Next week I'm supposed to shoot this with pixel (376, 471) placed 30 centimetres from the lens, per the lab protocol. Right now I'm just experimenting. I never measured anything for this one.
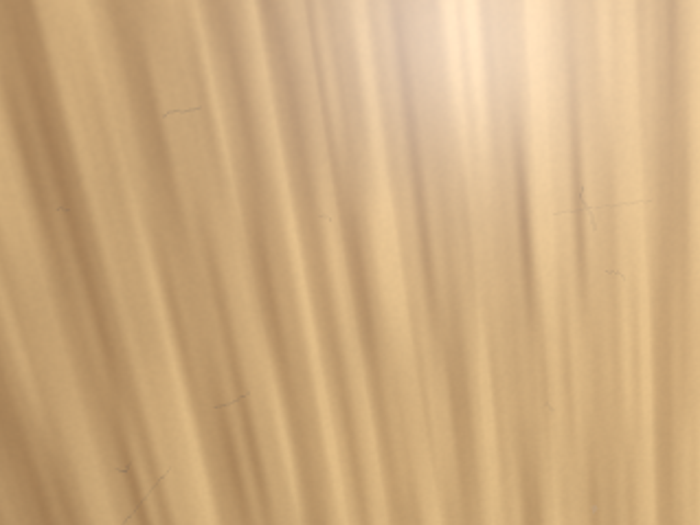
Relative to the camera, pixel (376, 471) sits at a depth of 17.3 centimetres.
